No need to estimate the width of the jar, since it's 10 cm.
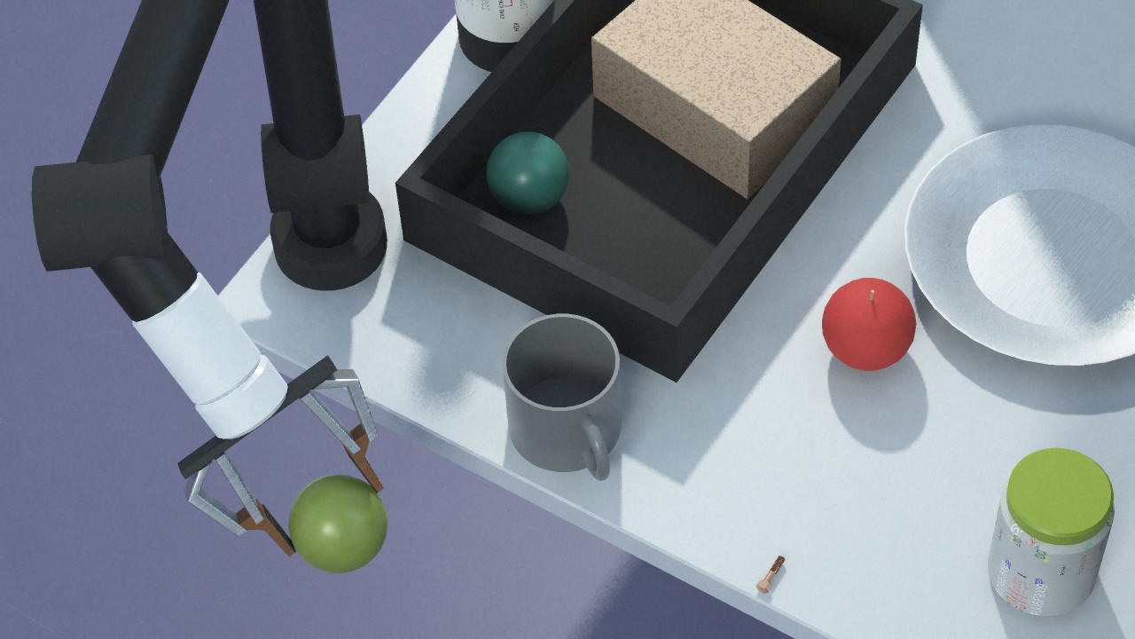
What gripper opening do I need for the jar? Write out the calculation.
True size ~ 10.0 cm, as given
No estimate is needed, so the answer is 10.0 cm.
